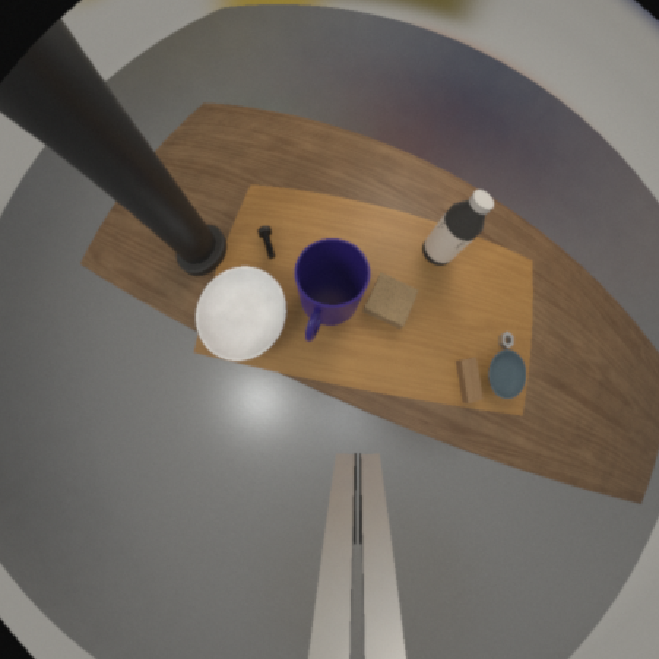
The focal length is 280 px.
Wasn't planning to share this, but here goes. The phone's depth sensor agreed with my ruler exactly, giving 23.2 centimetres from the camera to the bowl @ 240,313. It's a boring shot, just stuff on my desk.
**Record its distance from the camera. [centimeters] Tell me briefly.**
The bowl @ 240,313 sits 23.2 centimetres from the camera.

